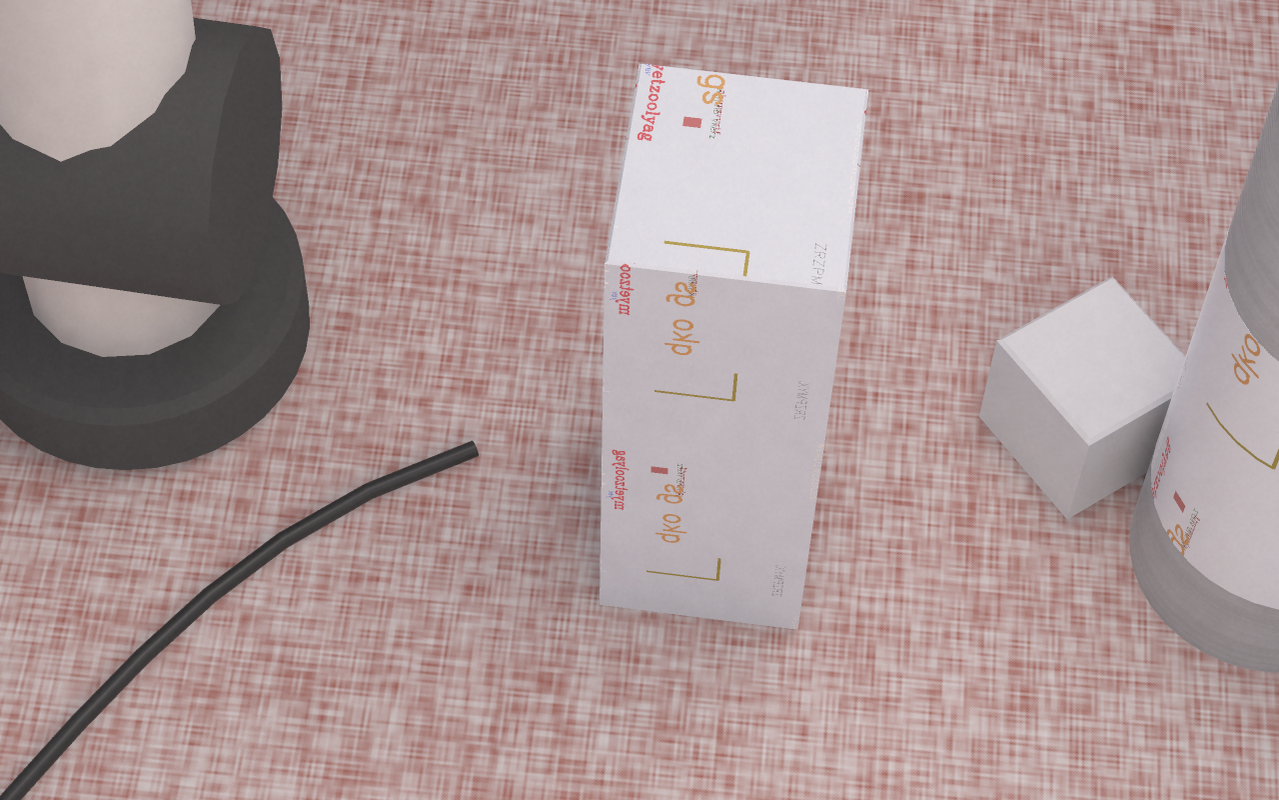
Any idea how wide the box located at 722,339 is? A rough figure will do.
approx. 6 centimetres
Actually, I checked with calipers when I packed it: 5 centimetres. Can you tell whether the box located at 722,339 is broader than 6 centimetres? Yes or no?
no
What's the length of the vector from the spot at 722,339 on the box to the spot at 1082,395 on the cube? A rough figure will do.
approx. 14 centimetres
